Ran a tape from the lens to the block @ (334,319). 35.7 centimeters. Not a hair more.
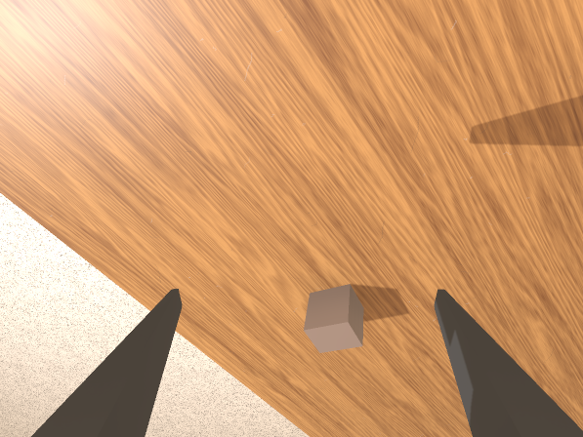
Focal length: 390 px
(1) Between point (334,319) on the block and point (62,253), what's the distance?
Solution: 165.7 centimeters
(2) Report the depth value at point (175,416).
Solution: That's 246.1 centimeters.
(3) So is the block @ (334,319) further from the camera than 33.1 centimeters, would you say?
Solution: Yes.
